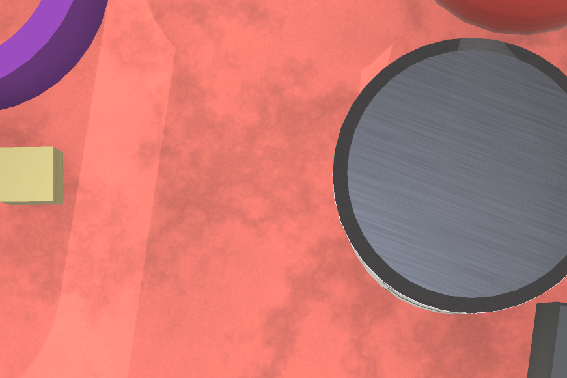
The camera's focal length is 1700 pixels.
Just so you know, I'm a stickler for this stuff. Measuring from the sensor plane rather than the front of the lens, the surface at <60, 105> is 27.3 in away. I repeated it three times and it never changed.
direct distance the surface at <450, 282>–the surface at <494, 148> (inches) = 1.8
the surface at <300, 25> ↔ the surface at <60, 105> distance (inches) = 4.1
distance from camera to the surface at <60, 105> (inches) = 27.3
